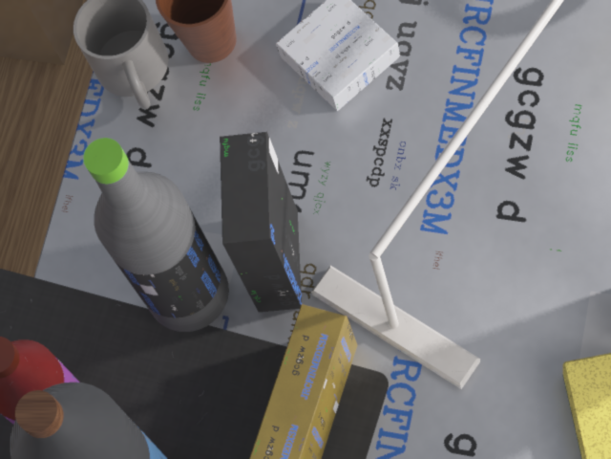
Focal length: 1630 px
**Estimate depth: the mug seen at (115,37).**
In camera coordinates, the mug seen at (115,37) has a depth of 158 cm.

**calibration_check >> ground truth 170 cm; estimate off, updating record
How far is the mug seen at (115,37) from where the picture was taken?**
Along the camera's viewing axis, the mug seen at (115,37) is 170 cm out.

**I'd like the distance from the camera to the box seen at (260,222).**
Along the camera's viewing axis, the box seen at (260,222) is 140 cm out.

